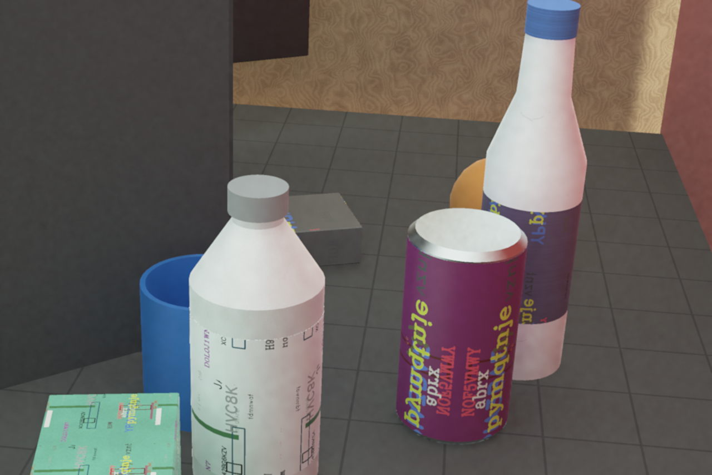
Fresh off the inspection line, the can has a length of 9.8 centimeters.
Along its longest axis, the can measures 9.8 centimeters.
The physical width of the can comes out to 4.7 centimeters.
